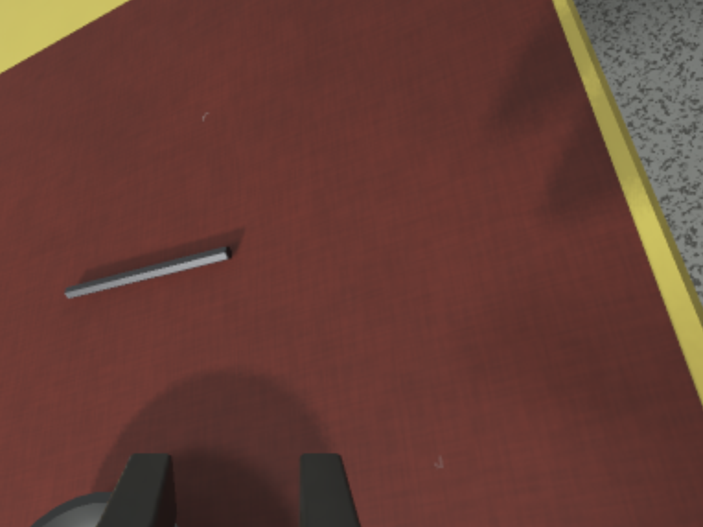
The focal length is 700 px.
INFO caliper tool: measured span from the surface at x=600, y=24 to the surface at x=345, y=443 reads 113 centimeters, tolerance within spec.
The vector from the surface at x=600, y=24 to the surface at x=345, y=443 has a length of 113 centimeters.
